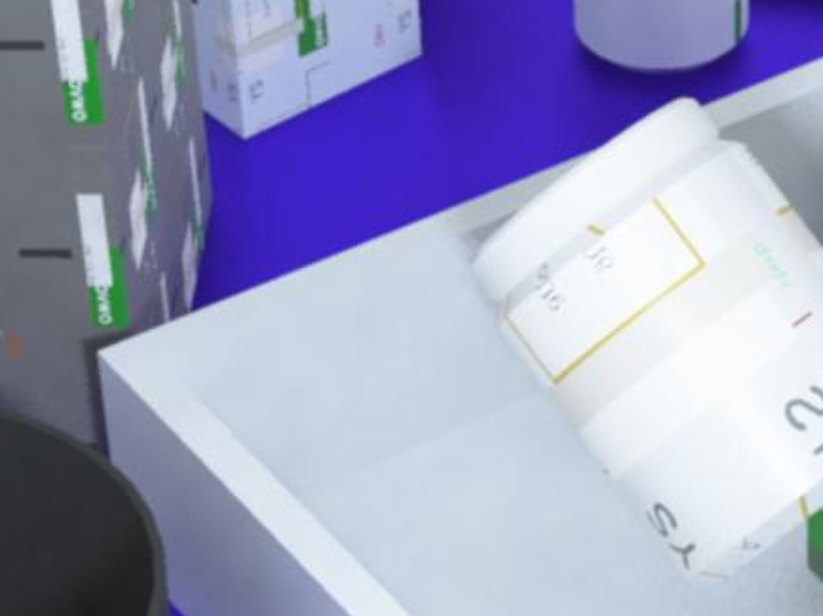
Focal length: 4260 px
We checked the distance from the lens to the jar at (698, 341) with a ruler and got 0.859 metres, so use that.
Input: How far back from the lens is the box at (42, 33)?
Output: 0.886 metres
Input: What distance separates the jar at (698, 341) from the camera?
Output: 0.859 metres
